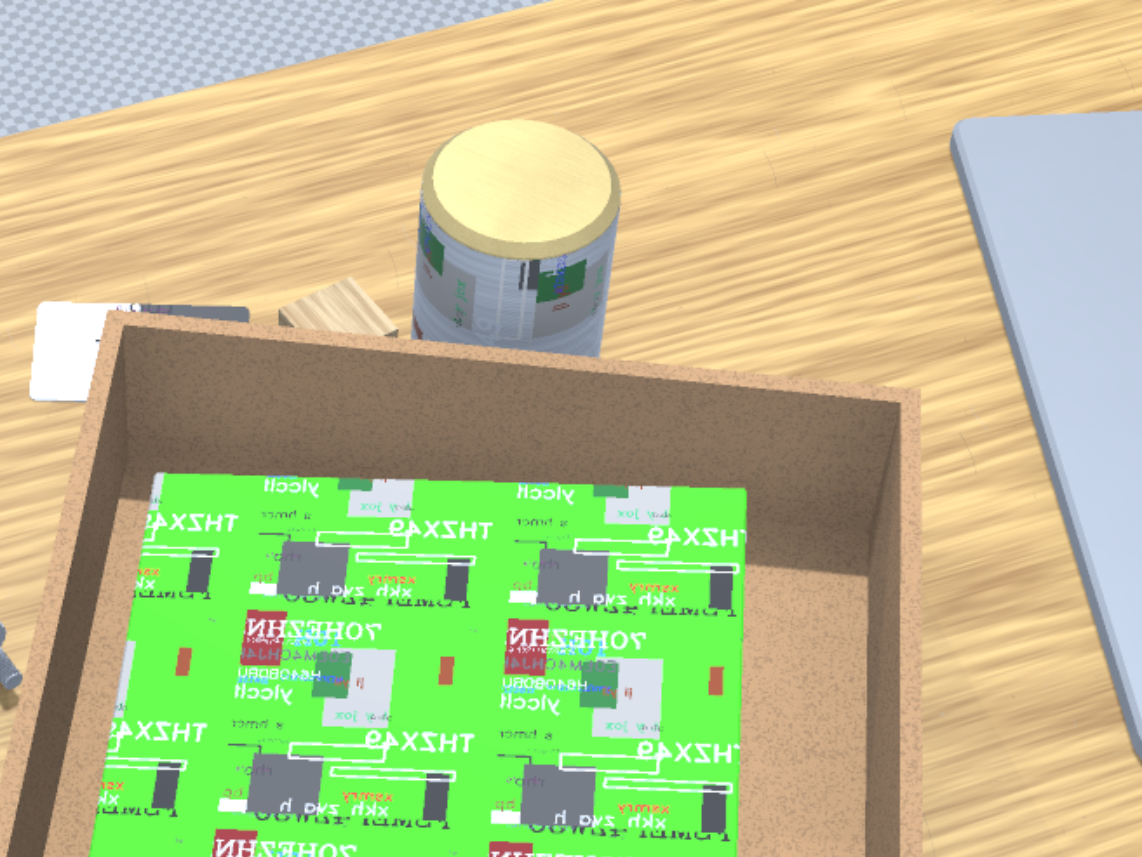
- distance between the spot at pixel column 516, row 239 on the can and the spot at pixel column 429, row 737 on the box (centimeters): 21.7
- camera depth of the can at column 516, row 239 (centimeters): 112.1
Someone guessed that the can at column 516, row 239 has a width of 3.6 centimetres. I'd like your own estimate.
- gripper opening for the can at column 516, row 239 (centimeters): 7.2
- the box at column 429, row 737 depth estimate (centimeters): 100.1
